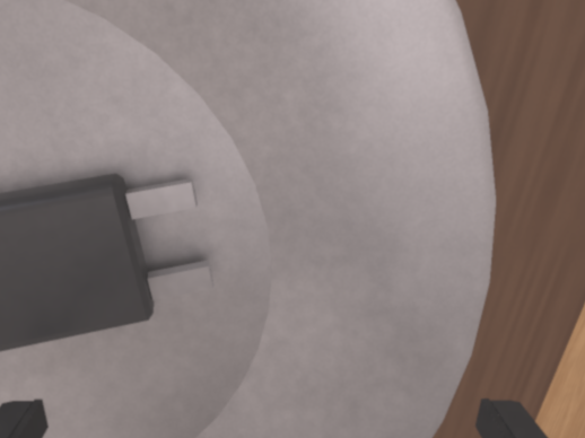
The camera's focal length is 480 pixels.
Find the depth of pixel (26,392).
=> Roughly 0.128 m.
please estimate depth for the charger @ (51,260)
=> Roughly 0.105 m.
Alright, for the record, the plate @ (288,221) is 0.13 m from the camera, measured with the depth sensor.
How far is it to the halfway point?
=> 0.065 m.
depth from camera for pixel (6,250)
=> Roughly 0.104 m.
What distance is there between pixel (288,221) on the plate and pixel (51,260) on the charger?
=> Roughly 0.059 m.
